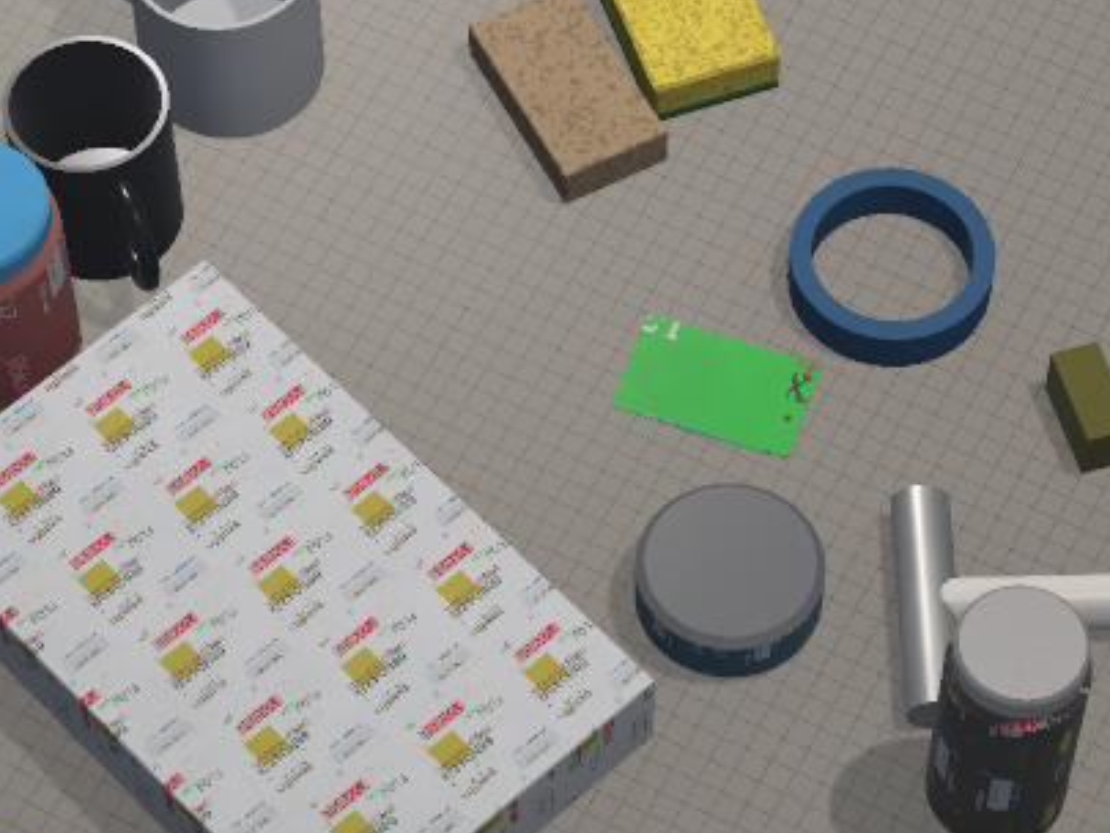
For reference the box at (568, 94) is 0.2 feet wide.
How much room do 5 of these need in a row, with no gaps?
1 foot
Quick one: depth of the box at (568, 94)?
6.9 feet
